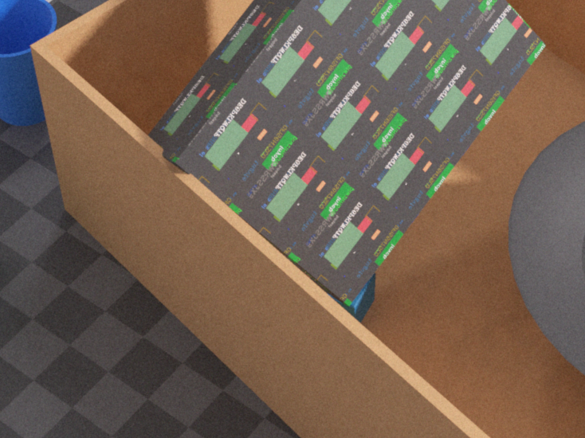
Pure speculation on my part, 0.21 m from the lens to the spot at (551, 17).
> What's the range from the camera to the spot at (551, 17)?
Approx. 1.127 m.
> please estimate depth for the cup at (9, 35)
Approx. 1.103 m.
